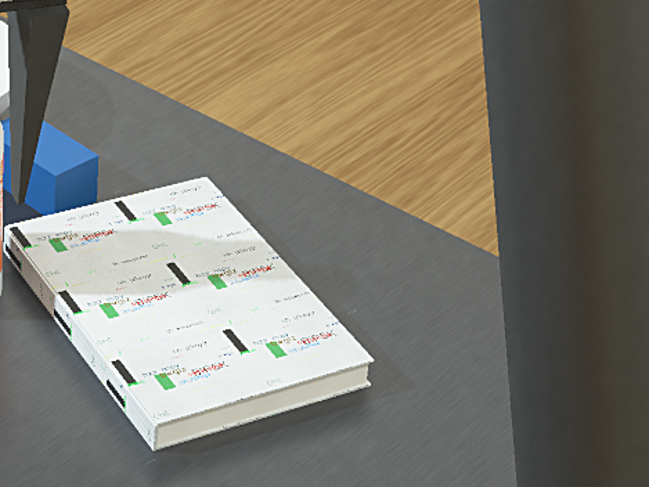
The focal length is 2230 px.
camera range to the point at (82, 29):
2763 mm
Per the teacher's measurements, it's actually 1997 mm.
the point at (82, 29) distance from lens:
1997 mm
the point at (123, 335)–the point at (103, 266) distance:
42 mm
